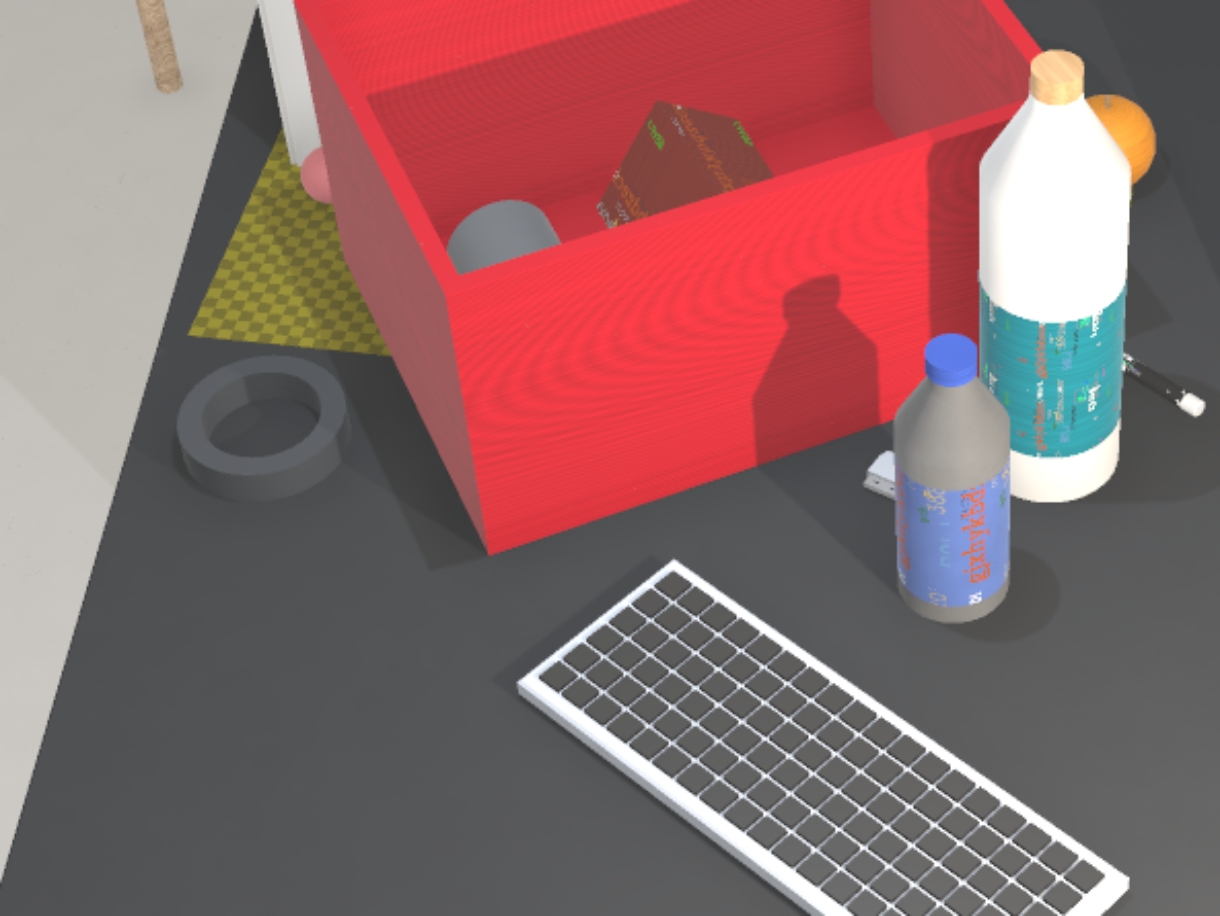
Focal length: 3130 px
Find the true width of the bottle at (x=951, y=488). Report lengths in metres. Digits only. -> 0.07
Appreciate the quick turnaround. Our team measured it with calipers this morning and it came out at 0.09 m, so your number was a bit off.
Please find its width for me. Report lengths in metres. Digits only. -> 0.09
